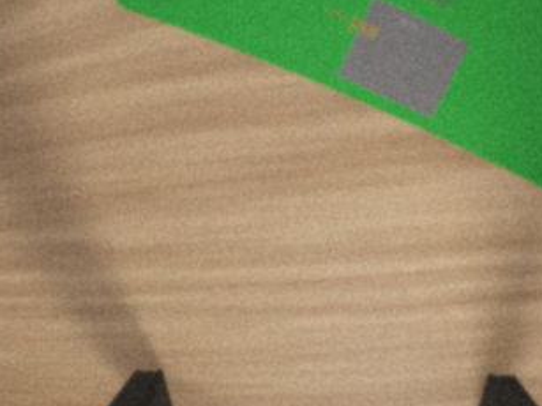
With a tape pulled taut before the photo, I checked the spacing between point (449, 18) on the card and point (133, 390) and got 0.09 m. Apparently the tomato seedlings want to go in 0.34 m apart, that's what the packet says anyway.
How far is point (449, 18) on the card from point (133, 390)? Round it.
0.09 m.

